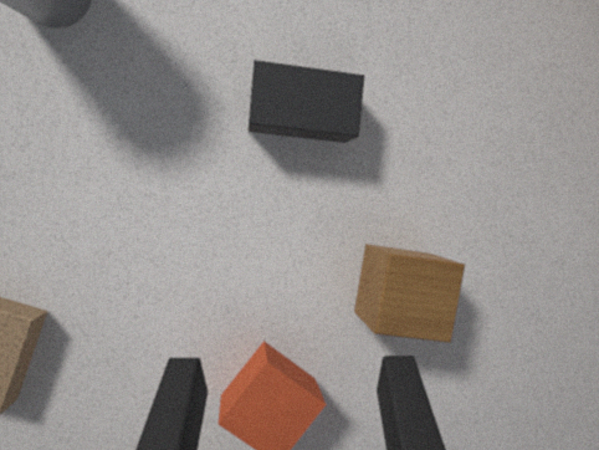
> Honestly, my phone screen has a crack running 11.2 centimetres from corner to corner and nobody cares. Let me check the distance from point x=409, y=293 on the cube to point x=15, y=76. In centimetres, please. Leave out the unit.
28.8
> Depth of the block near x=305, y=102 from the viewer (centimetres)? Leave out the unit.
26.2
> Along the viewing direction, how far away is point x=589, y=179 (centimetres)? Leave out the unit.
33.4
